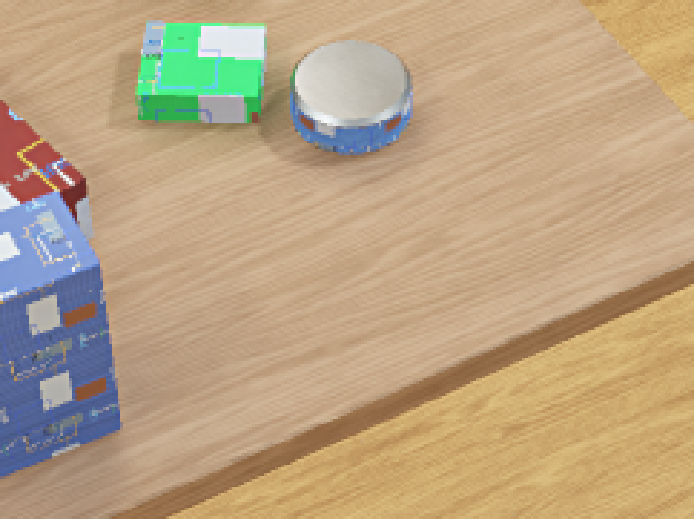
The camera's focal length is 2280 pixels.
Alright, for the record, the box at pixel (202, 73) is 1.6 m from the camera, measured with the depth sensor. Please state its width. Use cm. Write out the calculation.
Distance from the camera = 160.0 cm, as given
Edge pixels: (139, 73), (262, 73)
Span in pixels = 262 - 139 = 123 px
Real span = distance from the camera * span in pixels / focal length = 160.0 * 123 / 2280 = 8.6 cm
